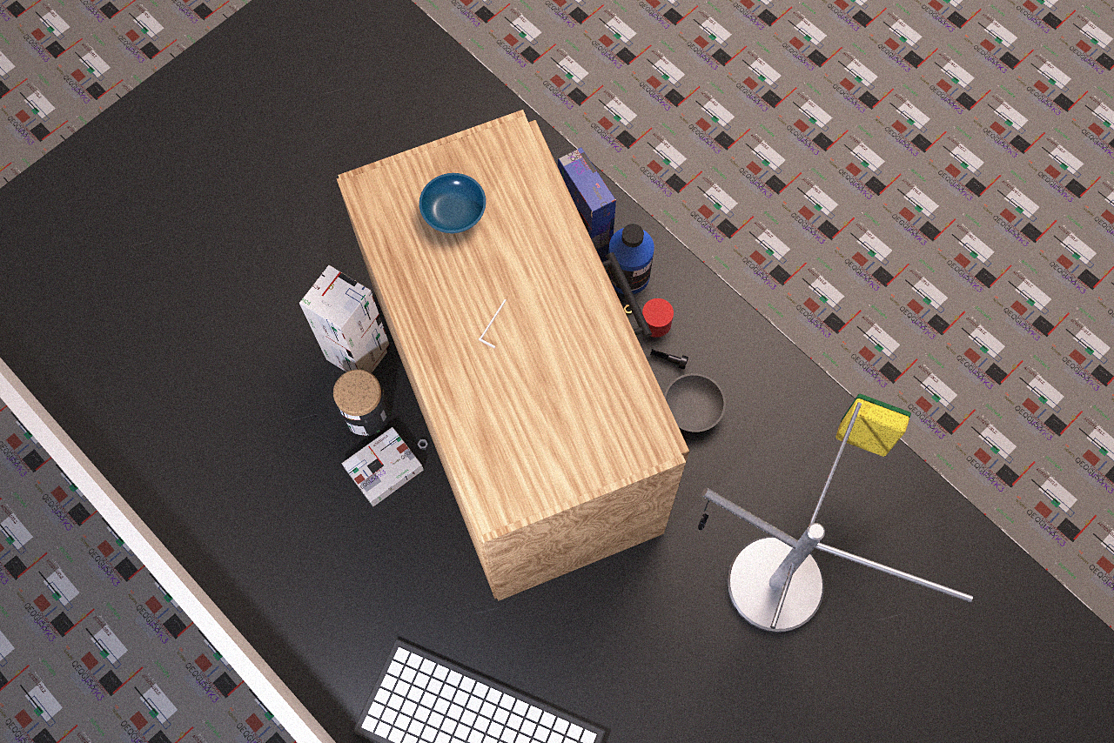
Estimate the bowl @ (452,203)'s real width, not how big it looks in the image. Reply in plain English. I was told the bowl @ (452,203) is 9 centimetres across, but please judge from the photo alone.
The bowl @ (452,203) measures 8 centimetres across.

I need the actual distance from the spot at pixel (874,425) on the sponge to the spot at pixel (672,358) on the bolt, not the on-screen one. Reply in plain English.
Between the spot at pixel (874,425) on the sponge and the spot at pixel (672,358) on the bolt, the distance is 36 centimetres.

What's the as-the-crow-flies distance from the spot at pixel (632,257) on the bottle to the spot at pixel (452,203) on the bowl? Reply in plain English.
In the real scene, the spot at pixel (632,257) on the bottle and the spot at pixel (452,203) on the bowl are separated by 33 centimetres, point to point.

